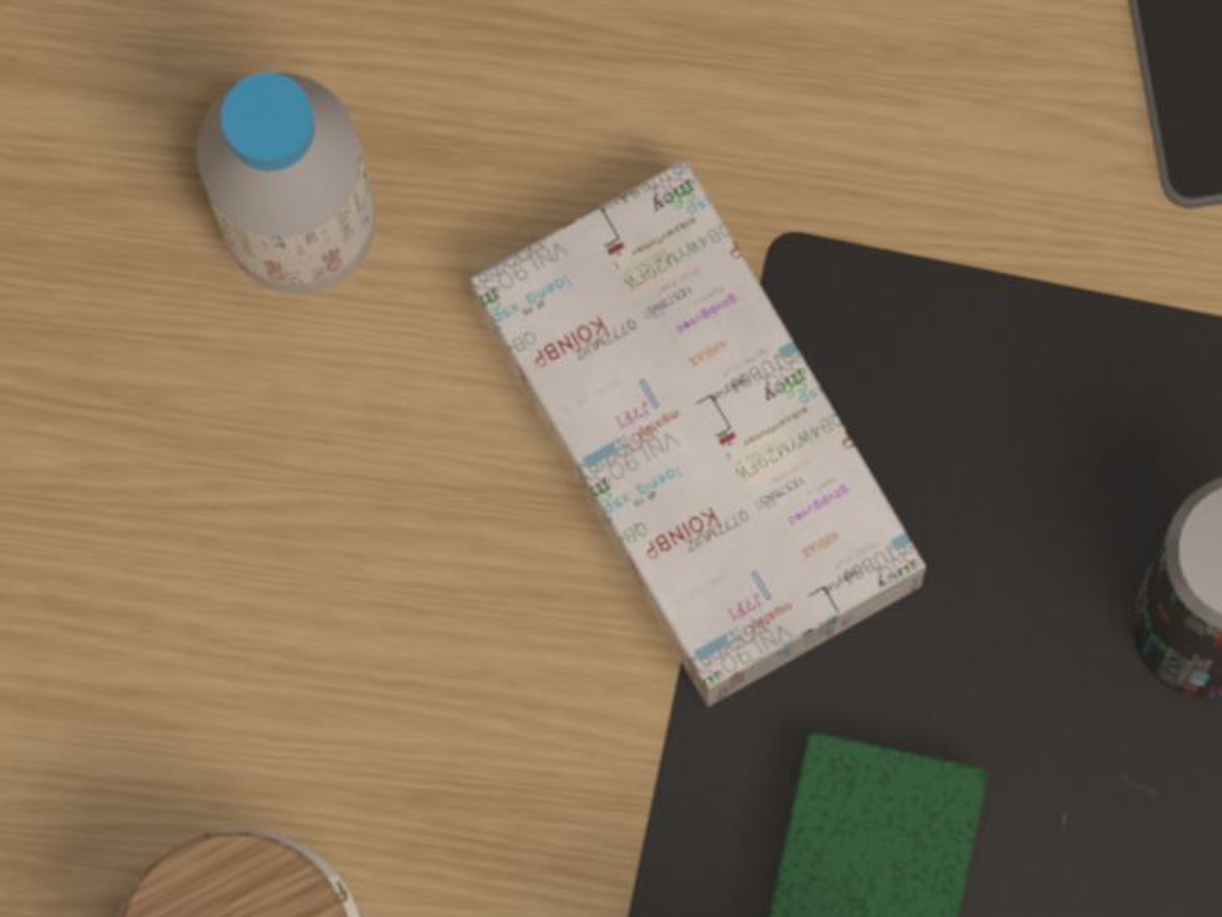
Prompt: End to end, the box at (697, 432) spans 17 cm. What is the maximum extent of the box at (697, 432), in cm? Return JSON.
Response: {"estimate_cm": 17}

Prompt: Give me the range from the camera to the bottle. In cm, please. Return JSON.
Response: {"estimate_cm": 159}

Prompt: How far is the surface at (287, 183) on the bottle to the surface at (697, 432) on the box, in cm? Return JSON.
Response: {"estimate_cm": 17}

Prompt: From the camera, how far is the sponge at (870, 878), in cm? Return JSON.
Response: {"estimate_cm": 163}

